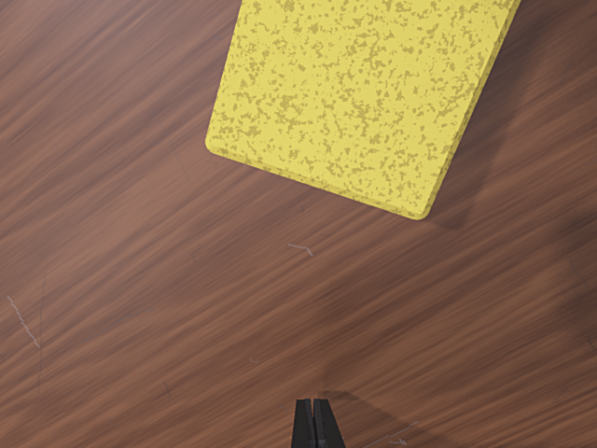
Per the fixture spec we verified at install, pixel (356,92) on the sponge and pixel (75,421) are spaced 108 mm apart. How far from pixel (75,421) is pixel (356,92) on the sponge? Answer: 108 mm
